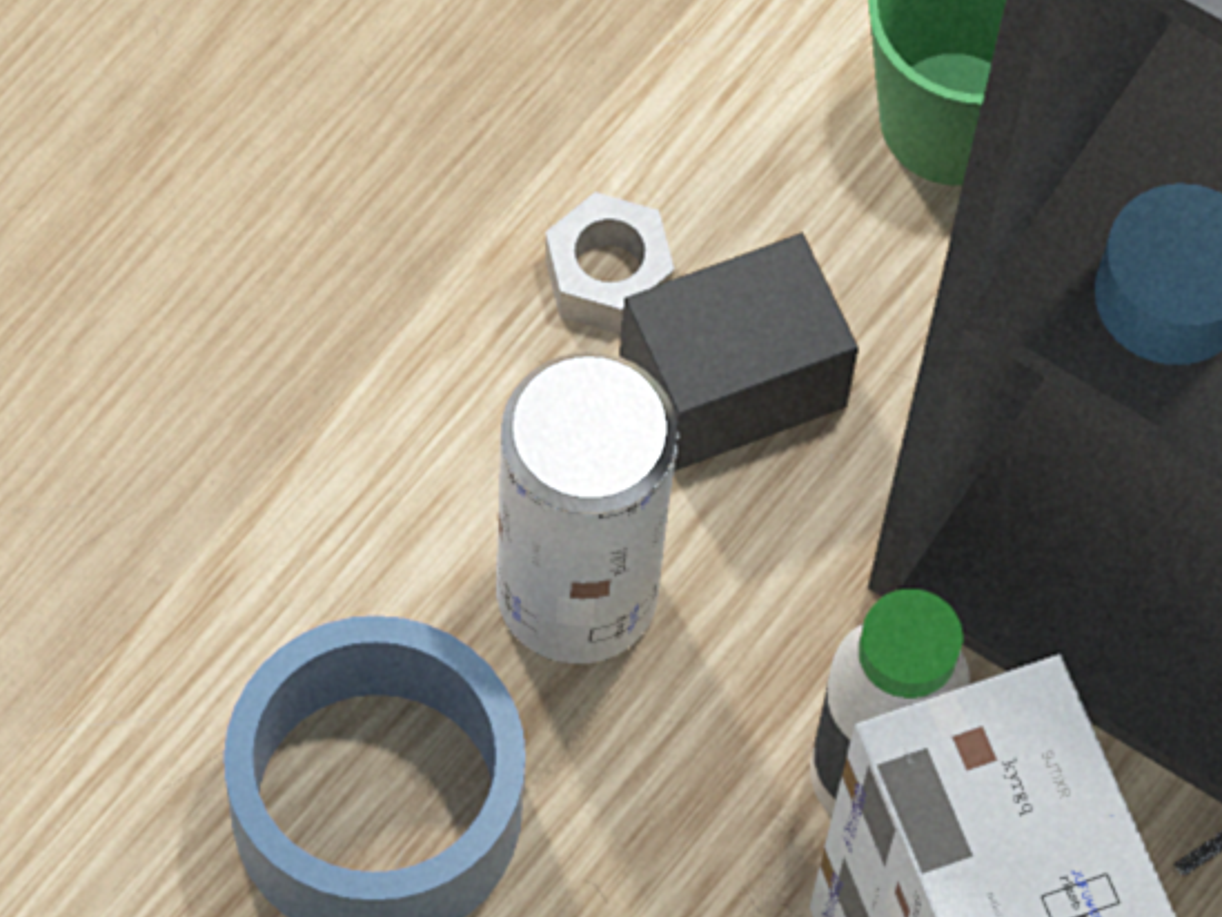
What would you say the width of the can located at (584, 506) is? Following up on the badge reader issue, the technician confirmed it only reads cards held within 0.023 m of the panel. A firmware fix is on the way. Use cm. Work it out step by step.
Depth ≈ 132.4 cm
Edge pixels: (498, 503), (665, 513)
Apparent size = √((665 − 498)² + (513 − 503)²) = 167 px
Focal length ≈ 4370 px
Physical size = depth × apparent size / focal length = 132.4 × 167 / 4370 = 5.1 cm
